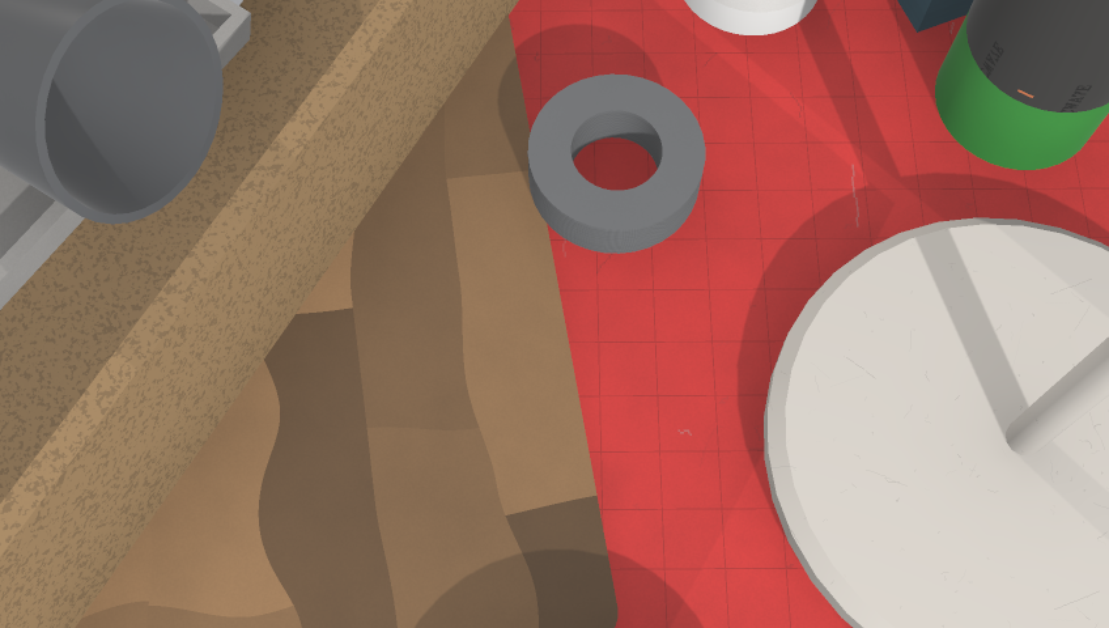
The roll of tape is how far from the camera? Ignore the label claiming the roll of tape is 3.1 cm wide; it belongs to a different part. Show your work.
True span ≈ 6.1 cm
Edges: (528, 164), (704, 164)
Span in the image = 704 - 528 = 176 px
Focal length ≈ 1290 px
Distance = focal length * true span / span in the image = 1290 * 6.1 / 176 = 44.7 cm
